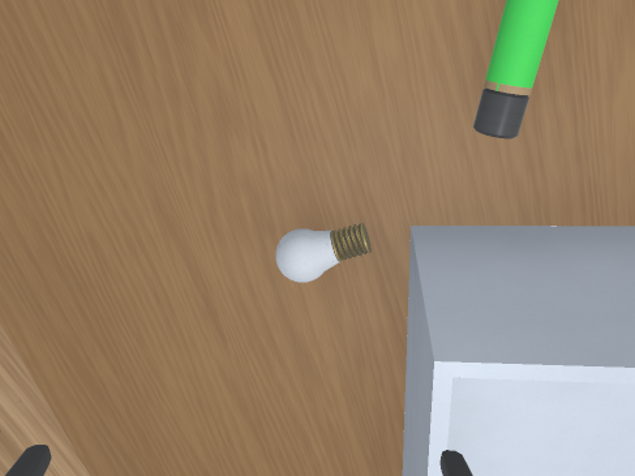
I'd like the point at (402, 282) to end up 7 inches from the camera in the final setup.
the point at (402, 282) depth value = 8 inches.
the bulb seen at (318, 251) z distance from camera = 7 inches.
